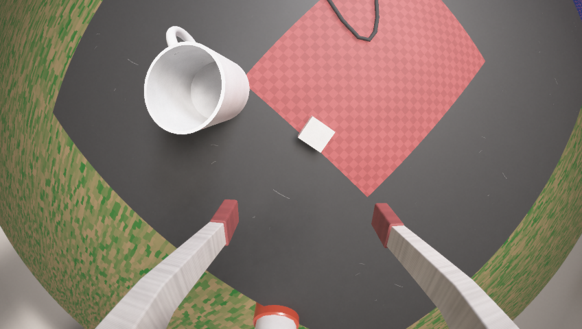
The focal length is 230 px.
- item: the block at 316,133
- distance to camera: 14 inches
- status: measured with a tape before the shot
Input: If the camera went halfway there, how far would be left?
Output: 7 inches.
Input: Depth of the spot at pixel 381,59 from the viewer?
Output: 13.4 inches.
